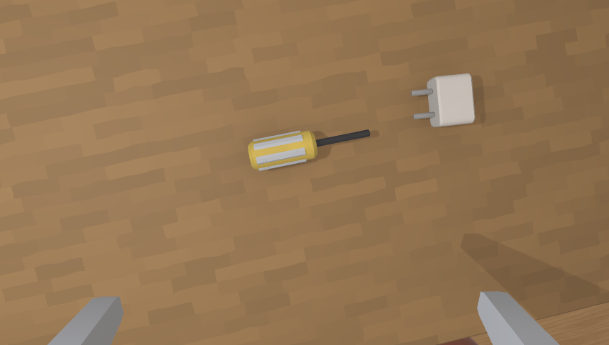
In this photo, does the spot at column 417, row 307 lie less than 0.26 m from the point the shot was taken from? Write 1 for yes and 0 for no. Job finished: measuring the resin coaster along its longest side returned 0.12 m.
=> 0
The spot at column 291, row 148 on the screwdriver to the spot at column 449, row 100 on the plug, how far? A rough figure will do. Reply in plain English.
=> Estimated: 0.13 m.
